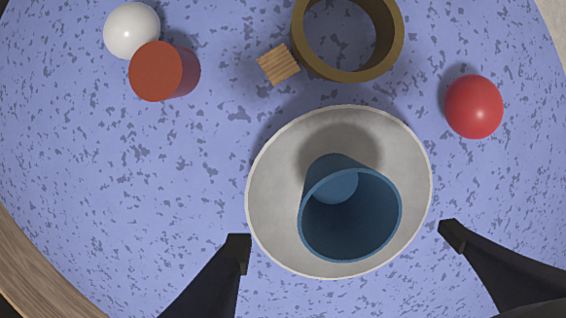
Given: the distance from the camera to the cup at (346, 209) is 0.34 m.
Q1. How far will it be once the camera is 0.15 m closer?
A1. It works out to 0.19 m.

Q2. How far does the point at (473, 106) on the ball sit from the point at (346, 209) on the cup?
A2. 0.206 m

